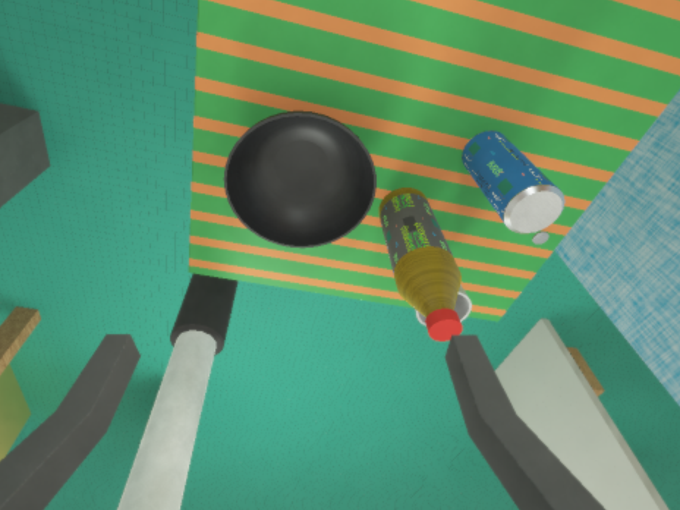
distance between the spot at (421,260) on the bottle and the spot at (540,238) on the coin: 26.2 cm
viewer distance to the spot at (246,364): 220.2 cm
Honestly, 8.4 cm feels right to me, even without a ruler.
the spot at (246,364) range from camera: 220.2 cm
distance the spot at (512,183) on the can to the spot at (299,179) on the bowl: 23.4 cm
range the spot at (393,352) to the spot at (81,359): 177.7 cm
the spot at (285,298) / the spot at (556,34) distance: 162.6 cm
